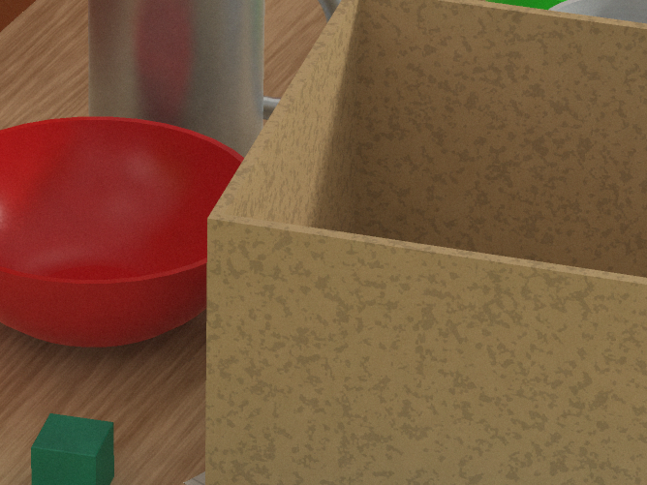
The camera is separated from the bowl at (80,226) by 1.74 m.
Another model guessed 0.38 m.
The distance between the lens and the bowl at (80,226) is 1.74 m.
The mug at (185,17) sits 1.74 m from the camera.
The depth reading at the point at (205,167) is 1.73 m.
